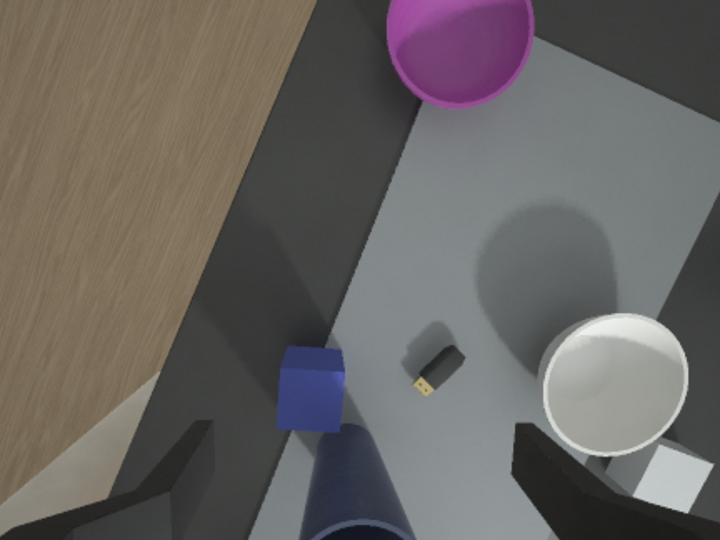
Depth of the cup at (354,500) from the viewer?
0.168 meters.
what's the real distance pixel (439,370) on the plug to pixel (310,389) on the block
0.097 meters.
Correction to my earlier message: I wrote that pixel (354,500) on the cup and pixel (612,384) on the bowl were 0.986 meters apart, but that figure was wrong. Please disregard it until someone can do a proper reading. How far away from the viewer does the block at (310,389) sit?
0.202 meters.
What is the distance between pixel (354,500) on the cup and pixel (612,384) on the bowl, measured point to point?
0.221 meters.
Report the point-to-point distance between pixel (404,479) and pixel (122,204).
0.885 meters.
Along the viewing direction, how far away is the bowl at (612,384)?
0.266 meters.
